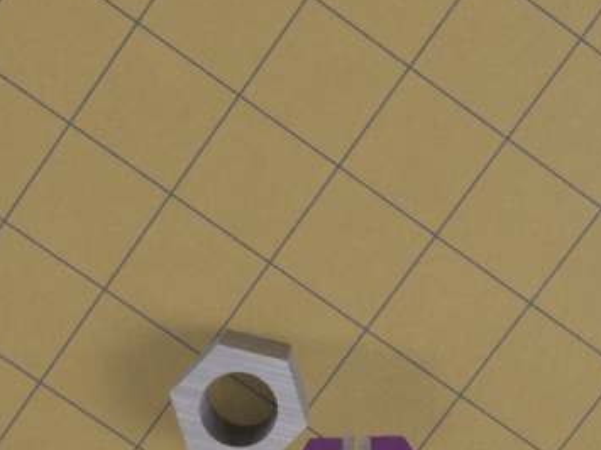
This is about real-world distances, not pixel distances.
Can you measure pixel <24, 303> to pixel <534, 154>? Approximately 17 centimeters
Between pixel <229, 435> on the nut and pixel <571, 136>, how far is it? Approximately 15 centimeters
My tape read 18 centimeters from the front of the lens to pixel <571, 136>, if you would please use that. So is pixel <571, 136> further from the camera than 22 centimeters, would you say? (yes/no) No
